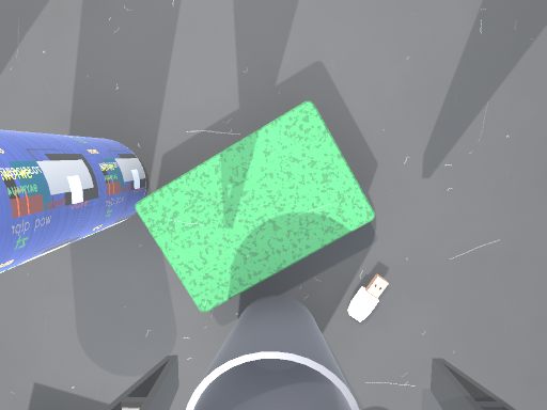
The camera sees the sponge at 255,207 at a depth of 19.9cm.
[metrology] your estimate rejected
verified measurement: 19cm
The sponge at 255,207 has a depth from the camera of 19cm.
